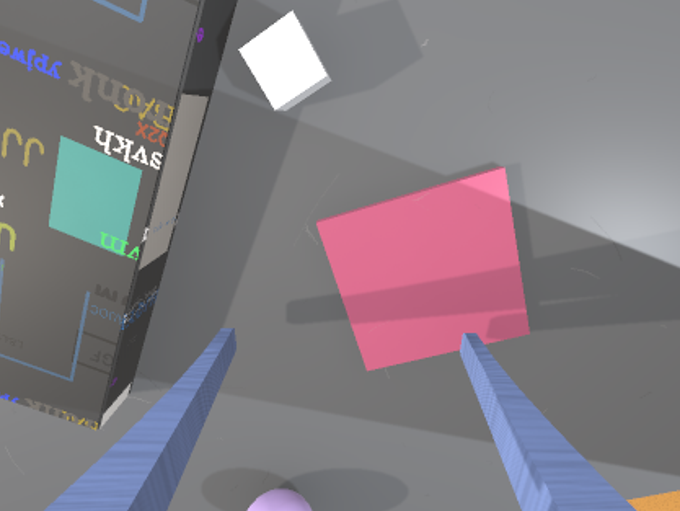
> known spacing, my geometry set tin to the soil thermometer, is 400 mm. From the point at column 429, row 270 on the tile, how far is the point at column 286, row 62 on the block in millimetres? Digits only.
94
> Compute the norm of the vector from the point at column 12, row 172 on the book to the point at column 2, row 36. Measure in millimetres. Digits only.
41
